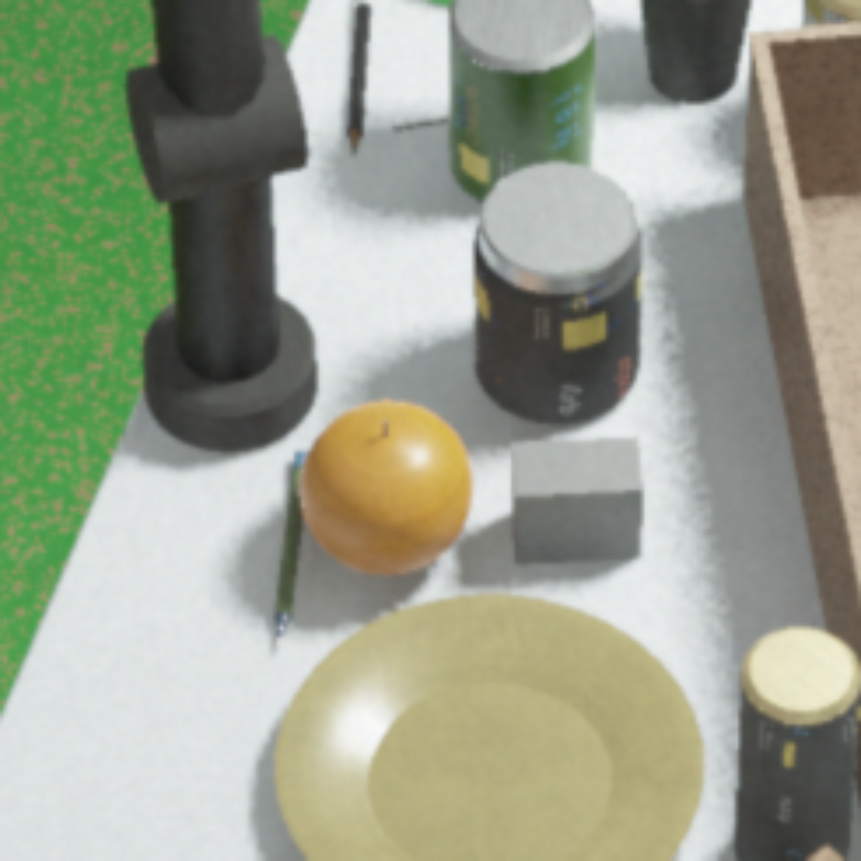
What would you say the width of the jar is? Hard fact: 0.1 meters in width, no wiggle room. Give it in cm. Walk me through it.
True size ≈ 10.0 cm (as stated)
So the width is 10.0 cm.
